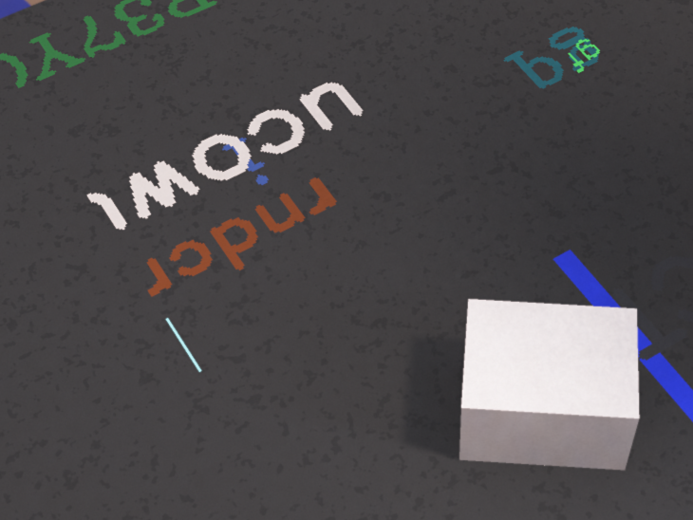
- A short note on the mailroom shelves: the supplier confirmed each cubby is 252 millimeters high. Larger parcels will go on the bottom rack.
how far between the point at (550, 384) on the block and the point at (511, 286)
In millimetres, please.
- Looks like 50 millimeters.
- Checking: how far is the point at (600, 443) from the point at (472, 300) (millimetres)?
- approx 43 millimeters
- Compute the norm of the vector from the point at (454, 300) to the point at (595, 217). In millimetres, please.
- 46 millimeters
